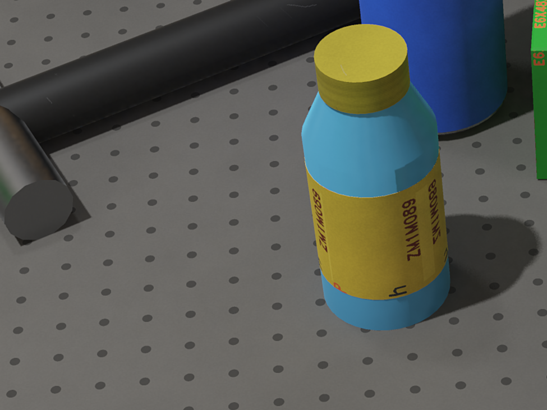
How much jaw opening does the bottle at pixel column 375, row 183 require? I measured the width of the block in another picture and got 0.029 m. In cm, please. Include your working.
Depth ≈ 72.0 cm
Edges: (308, 185), (440, 168)
Span in the image = √((440 - 308)² + (185 - 168)²) = 133 px
Focal length ≈ 2180 px
Physical span = depth · span in the image / focal length = 72.0 · 133 / 2180 = 4.4 cm
